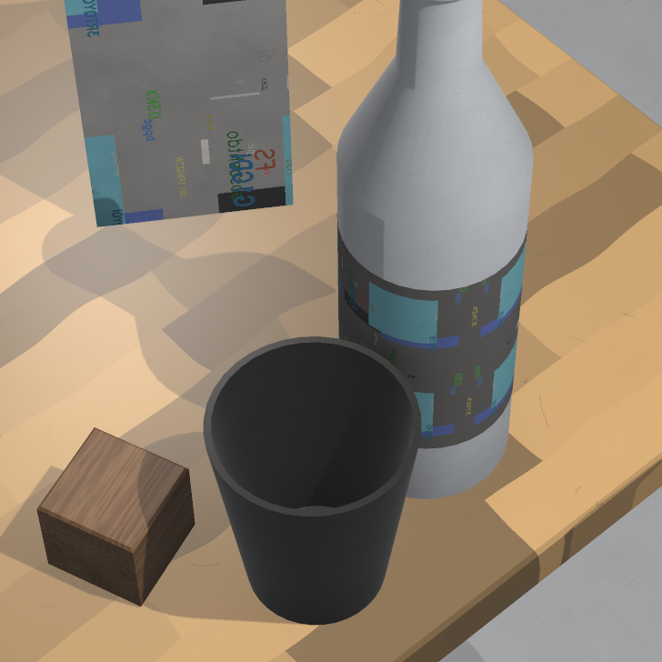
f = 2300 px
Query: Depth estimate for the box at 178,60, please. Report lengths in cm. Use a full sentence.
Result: The box at 178,60 has a depth from the camera of 102.4 centimetres.
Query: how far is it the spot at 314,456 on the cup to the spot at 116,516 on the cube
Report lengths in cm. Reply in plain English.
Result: Straight-line distance, the spot at 314,456 on the cup to the spot at 116,516 on the cube: 9 centimetres.
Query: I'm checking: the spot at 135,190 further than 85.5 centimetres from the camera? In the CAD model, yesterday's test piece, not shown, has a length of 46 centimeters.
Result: yes
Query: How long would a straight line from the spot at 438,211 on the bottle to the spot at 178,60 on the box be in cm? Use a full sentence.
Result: In the real scene, the spot at 438,211 on the bottle and the spot at 178,60 on the box are separated by 21 centimetres, point to point.
